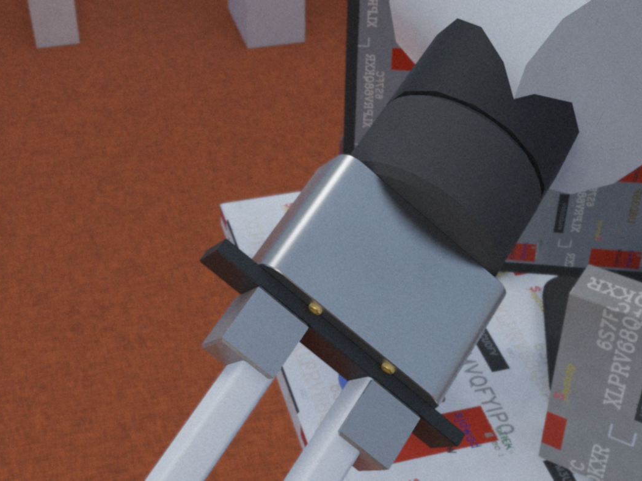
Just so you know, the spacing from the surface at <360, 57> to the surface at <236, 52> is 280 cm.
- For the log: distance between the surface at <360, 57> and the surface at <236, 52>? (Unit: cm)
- 280 cm
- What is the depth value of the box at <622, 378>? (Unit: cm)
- The camera is 91.5 cm from the box at <622, 378>.
